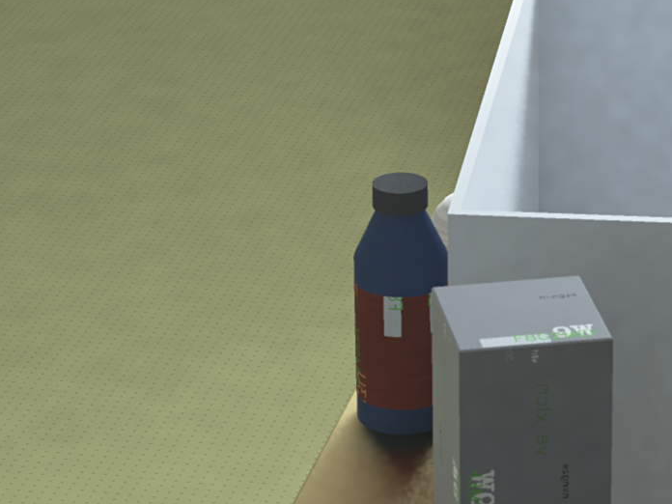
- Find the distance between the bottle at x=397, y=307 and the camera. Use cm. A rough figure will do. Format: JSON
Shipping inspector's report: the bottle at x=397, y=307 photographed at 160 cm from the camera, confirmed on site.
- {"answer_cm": 160}
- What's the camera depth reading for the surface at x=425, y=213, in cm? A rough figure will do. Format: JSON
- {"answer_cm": 160}
